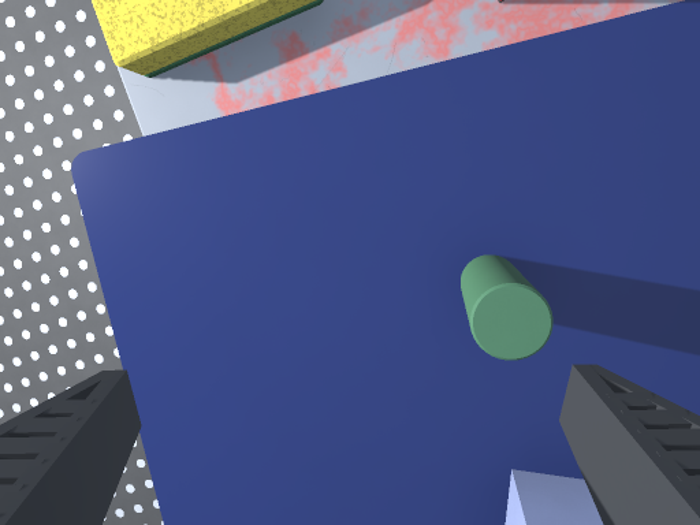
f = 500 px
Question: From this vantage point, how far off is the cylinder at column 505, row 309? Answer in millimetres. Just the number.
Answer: 188

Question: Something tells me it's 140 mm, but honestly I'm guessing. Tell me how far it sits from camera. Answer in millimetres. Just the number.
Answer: 188

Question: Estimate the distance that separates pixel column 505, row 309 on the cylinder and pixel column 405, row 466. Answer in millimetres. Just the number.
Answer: 148

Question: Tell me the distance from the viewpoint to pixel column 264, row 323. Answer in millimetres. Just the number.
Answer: 294

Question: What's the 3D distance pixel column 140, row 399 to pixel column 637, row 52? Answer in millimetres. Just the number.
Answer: 340

